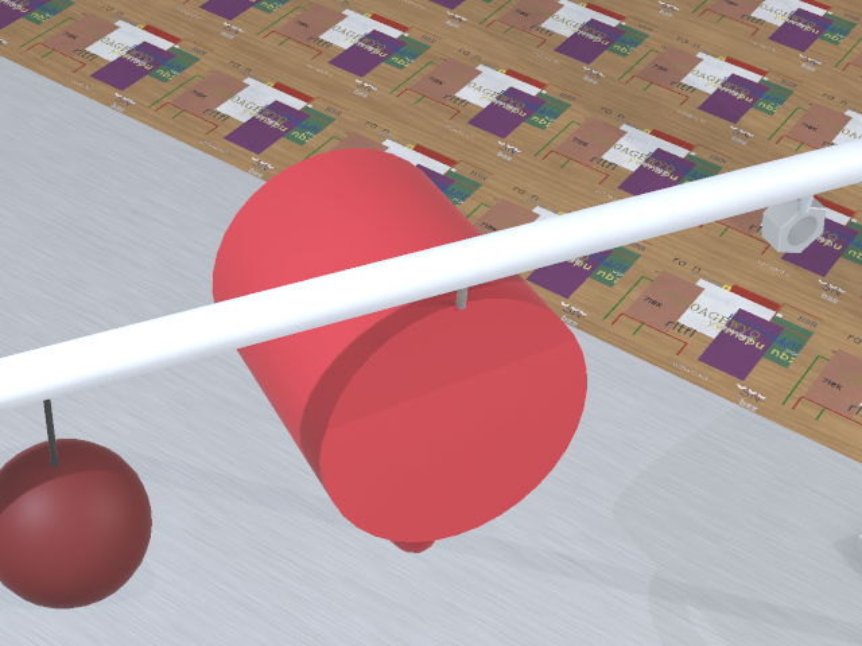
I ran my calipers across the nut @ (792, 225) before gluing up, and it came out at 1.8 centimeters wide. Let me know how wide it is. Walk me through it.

Physical size ~ 1.8 cm (as stated)
Answer: 1.8 cm
